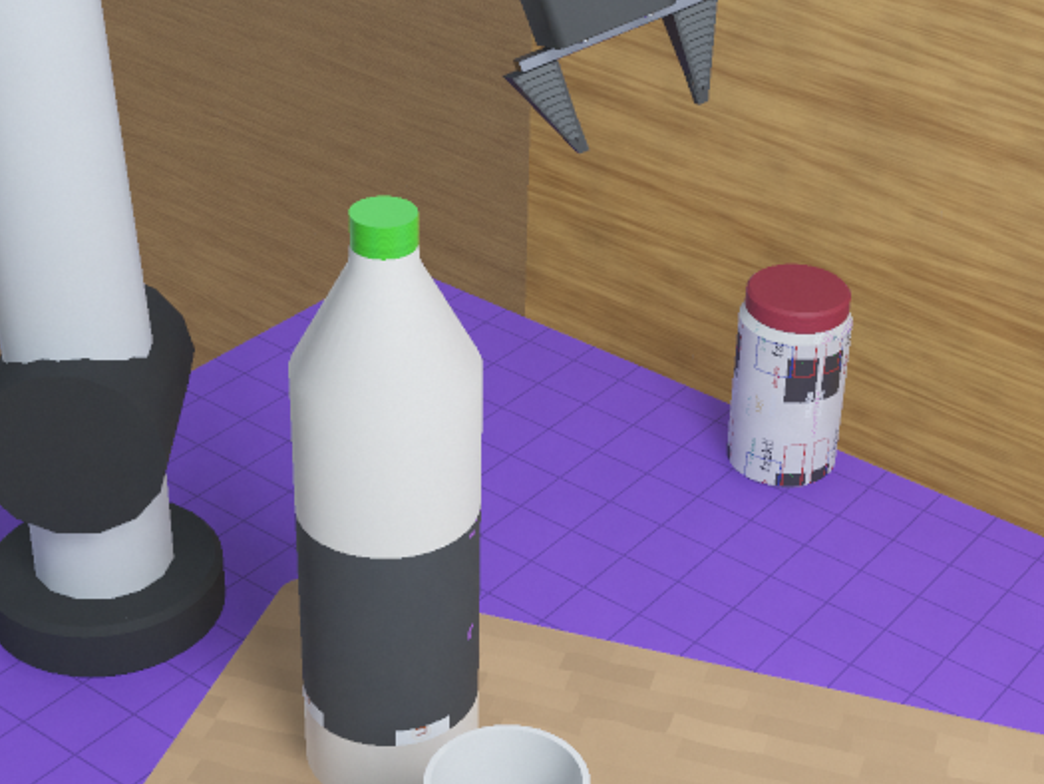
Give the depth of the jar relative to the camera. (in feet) 3.9 feet
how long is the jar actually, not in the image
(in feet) 0.5 feet
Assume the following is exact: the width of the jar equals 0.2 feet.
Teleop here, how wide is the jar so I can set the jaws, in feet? 0.2 feet
